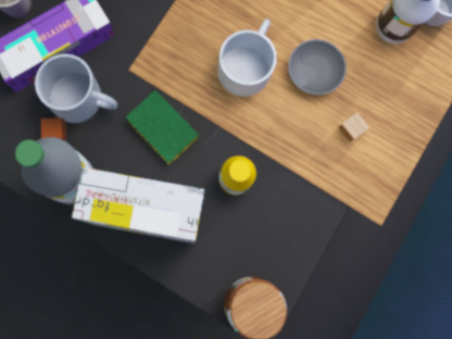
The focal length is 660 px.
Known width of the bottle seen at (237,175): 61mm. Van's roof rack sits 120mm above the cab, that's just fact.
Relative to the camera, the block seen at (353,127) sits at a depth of 1241mm.
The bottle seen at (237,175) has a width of 61mm.
